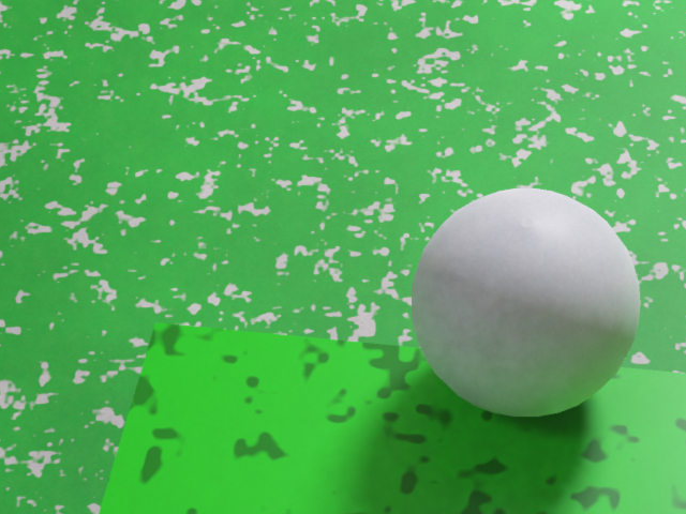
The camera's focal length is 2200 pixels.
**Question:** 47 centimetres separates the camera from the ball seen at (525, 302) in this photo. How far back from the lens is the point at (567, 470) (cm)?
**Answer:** 49.5

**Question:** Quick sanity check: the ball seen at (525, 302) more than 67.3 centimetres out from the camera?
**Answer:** no

